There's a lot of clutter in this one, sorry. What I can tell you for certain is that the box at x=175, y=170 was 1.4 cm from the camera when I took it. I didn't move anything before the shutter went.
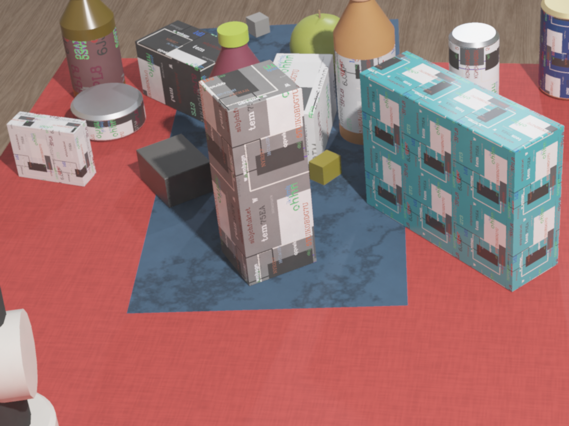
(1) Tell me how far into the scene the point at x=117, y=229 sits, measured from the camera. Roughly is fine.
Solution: Approx. 1.36 m
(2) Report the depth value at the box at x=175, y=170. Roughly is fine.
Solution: It looks closer to 1.37 m, so I'd double-check that 1.4 cm.
